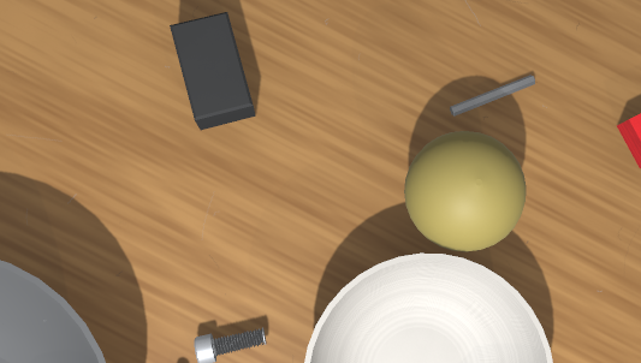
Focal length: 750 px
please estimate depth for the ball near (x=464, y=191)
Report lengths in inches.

Maybe 14.8 in.

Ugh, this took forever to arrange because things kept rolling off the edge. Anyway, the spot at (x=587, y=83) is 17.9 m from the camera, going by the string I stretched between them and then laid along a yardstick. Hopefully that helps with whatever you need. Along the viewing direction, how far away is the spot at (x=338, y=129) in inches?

It's roughly 17.6 in from the lens.

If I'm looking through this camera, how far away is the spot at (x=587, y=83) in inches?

Roughly 17.9 in. The 17.9 m figure must have the wrong number or unit.

